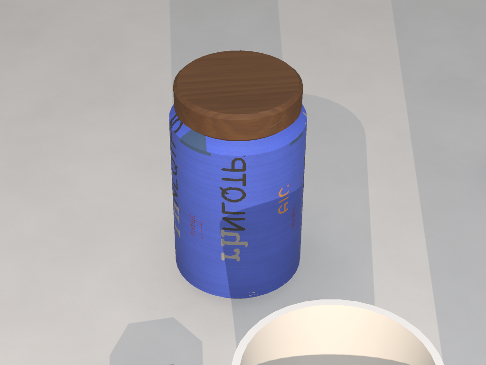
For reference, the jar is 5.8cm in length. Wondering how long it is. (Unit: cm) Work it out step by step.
Real span: about 5.8 cm (your figure)
No estimate is needed, so the answer is 5.8 cm.
